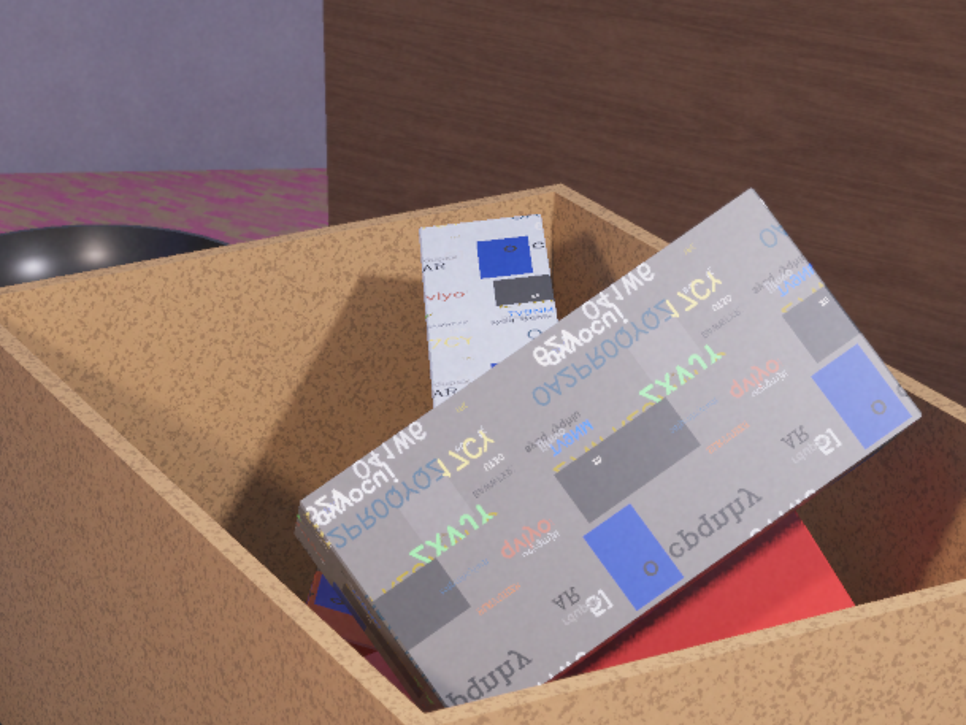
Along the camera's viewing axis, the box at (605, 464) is 929mm out.
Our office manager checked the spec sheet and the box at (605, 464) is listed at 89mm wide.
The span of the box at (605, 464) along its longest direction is 178mm.
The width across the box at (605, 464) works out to 89mm.
